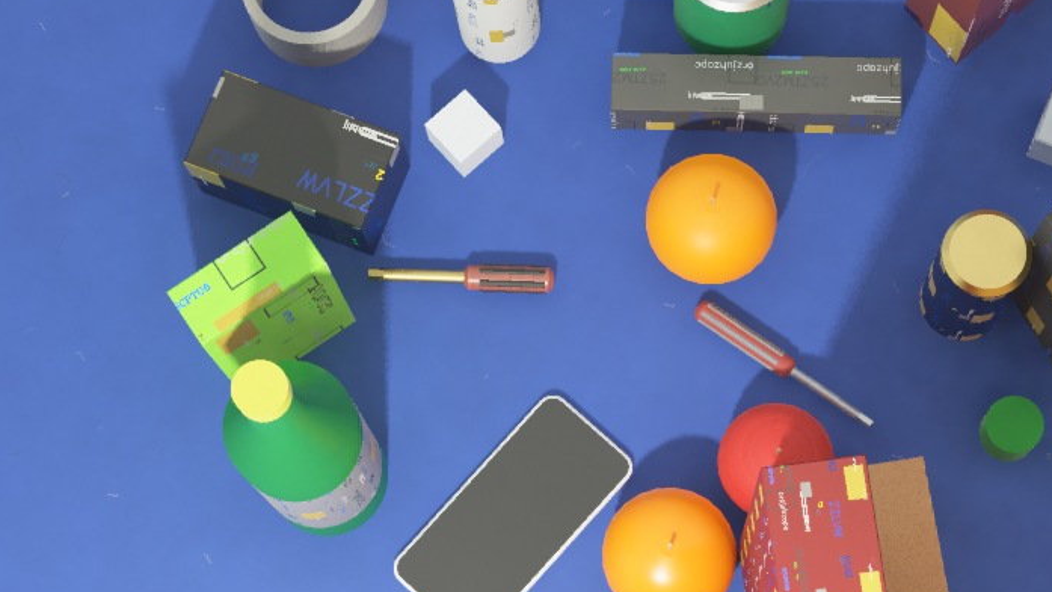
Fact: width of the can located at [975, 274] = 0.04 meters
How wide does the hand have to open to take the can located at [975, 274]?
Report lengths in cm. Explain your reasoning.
Actual size = 4.0 cm, as given
So the width is 4.0 cm.
